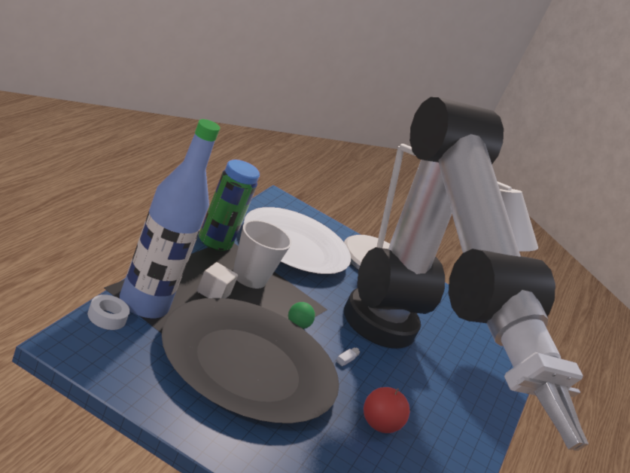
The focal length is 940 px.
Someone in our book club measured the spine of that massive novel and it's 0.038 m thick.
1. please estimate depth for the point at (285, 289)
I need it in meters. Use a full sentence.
The depth at the point at (285, 289) is 1.566 m.
